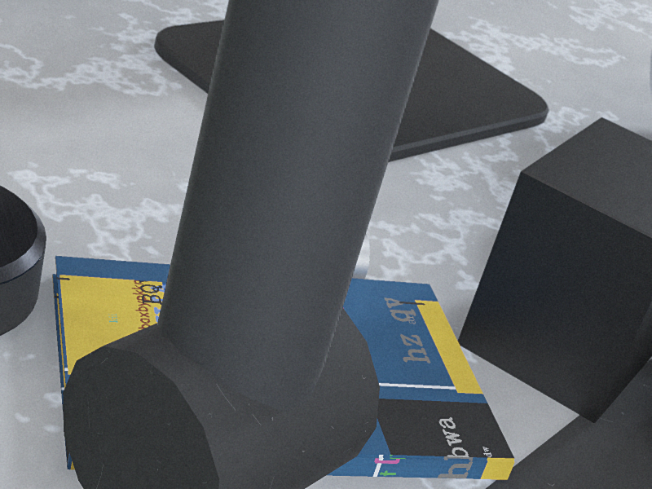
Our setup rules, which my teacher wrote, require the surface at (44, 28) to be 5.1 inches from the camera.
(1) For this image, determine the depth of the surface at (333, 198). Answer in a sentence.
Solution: The surface at (333, 198) has a depth from the camera of 11.5 inches.
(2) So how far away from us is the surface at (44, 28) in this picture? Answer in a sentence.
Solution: The z-distance from the camera to the surface at (44, 28) is 29.7 inches.
